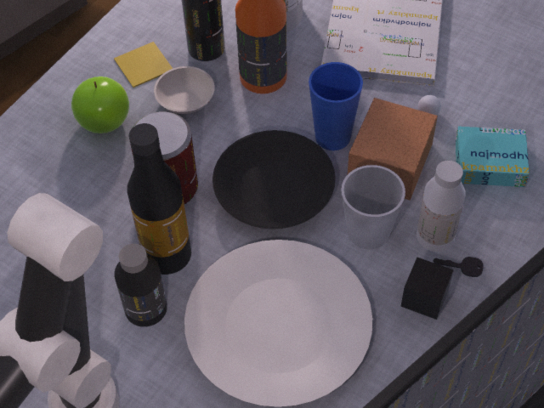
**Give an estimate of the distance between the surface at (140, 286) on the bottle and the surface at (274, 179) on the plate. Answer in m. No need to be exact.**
0.26

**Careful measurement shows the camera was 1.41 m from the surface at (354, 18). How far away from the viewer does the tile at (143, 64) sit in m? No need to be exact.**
1.38

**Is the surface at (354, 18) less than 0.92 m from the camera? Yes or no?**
No.

